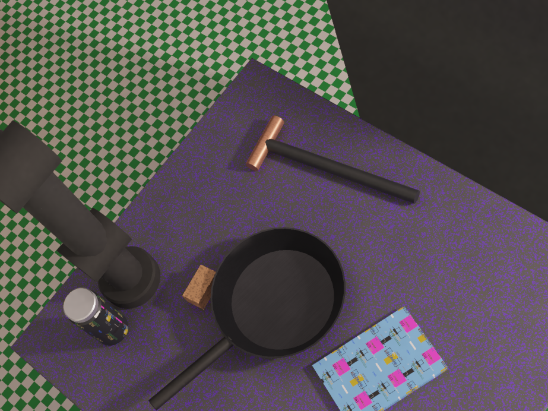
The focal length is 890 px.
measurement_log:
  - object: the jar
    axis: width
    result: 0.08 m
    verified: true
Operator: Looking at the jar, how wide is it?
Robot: 0.08 m wide.
